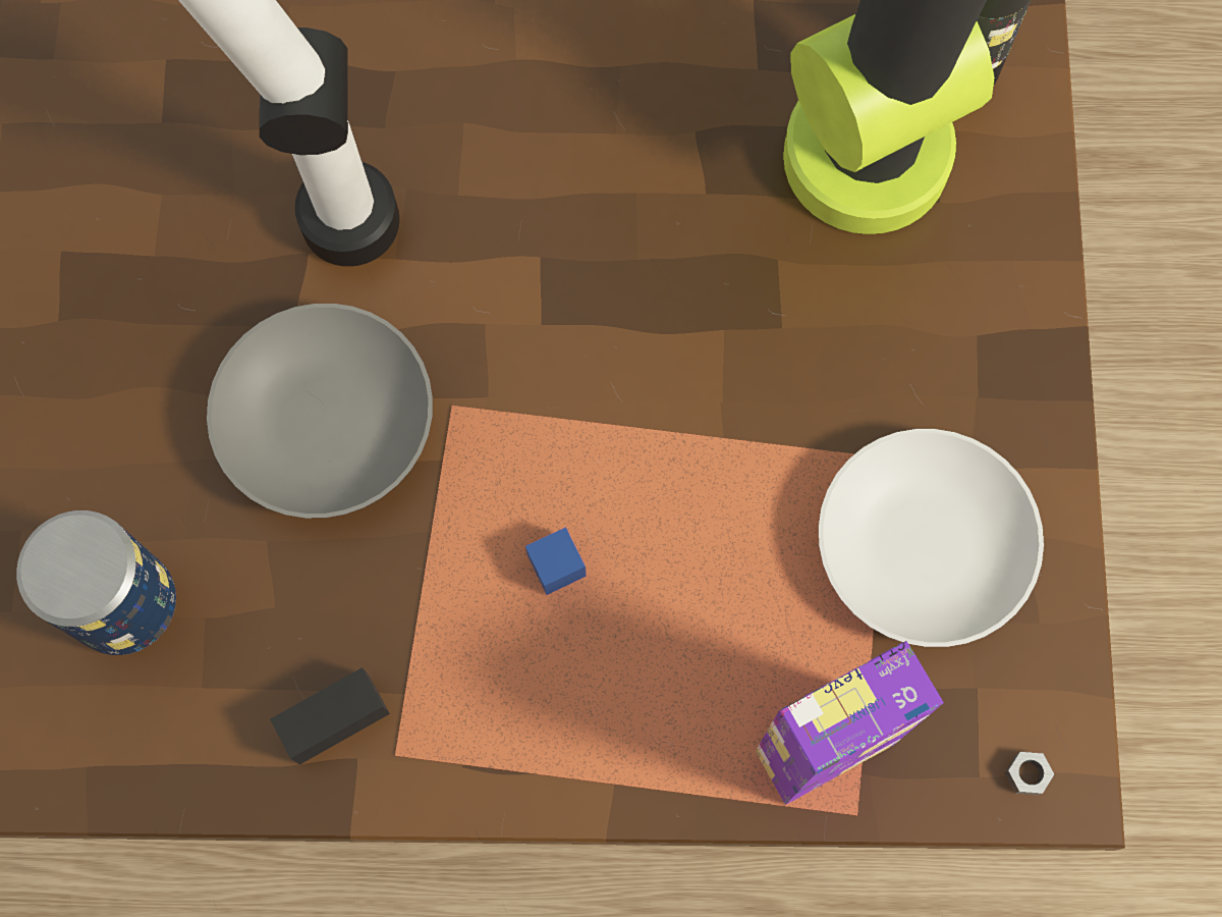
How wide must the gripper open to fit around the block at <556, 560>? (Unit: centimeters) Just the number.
3.1
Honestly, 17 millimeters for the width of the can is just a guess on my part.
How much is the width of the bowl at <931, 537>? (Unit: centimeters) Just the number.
14.9
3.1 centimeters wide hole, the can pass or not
No.
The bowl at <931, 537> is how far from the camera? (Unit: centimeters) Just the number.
118.4
